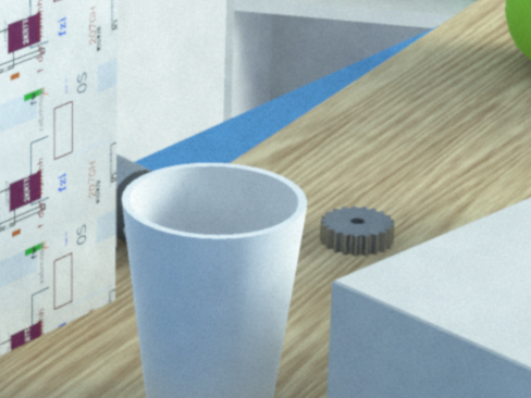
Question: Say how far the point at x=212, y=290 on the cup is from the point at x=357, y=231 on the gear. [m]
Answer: approx. 0.195 metres

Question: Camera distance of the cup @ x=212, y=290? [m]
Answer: approx. 1.011 metres

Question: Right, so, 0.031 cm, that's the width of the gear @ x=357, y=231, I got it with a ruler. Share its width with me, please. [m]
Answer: I think there's been a mix-up: it looks like 0.031 metres, not 0.031 cm.

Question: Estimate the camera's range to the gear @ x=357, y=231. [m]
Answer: approx. 1.192 metres

